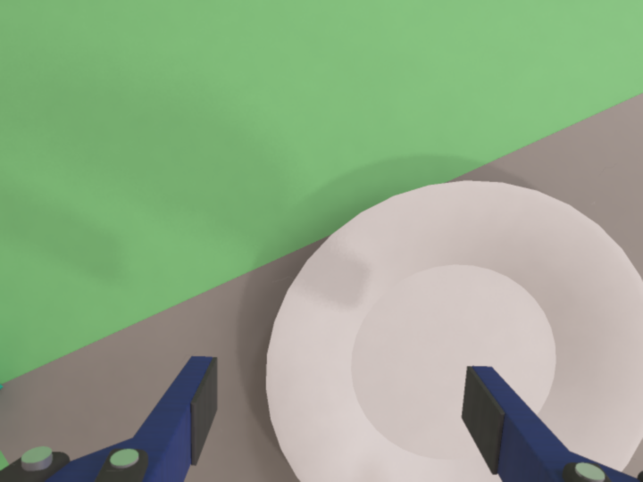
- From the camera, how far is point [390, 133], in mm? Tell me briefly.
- It's roughly 173 mm from the lens.
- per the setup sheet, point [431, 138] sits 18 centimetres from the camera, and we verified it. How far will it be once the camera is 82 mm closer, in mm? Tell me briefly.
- That comes to 98 mm.
